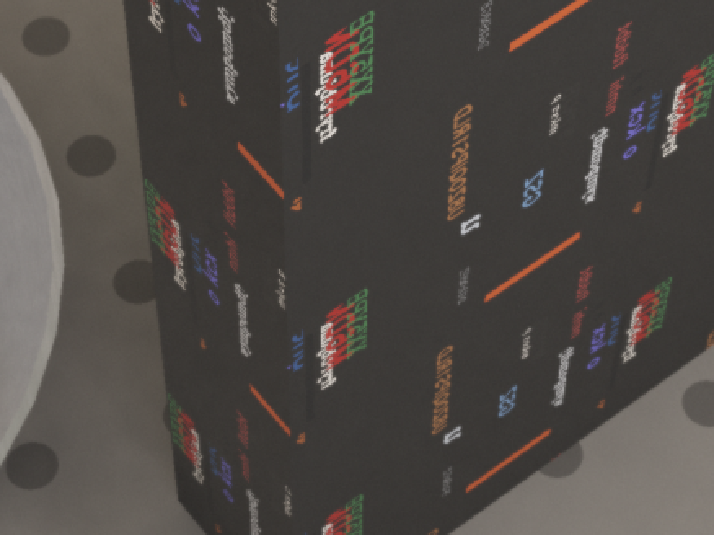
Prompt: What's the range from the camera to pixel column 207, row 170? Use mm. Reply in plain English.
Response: Its depth is about 563 mm.

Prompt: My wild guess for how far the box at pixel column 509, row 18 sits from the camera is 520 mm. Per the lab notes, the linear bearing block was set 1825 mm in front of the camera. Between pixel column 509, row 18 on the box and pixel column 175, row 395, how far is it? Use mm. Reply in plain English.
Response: 184 mm or so.

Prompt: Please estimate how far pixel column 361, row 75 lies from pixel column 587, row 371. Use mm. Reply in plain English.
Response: I get 221 mm.

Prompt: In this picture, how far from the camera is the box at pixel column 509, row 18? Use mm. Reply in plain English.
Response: Estimated at 541 mm.

